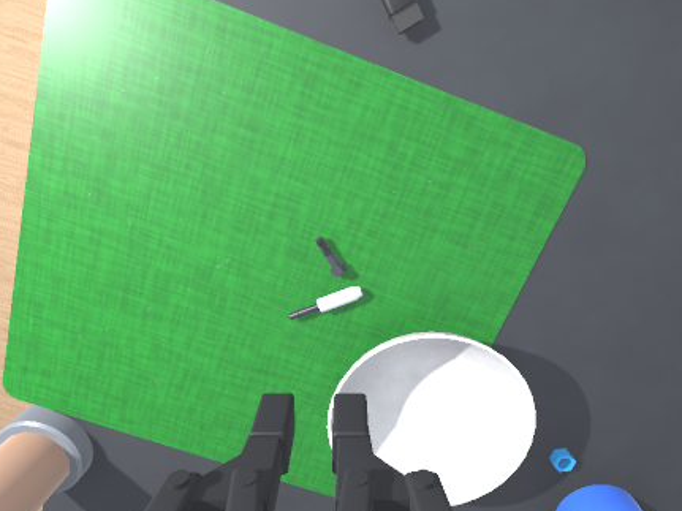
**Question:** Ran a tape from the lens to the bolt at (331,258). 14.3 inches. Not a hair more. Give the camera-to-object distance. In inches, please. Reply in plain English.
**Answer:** Relative to the camera, the bolt at (331,258) sits at a depth of 14.3 inches.

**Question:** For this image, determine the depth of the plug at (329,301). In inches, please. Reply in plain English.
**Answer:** The distance between the lens and the plug at (329,301) is 14.6 inches.

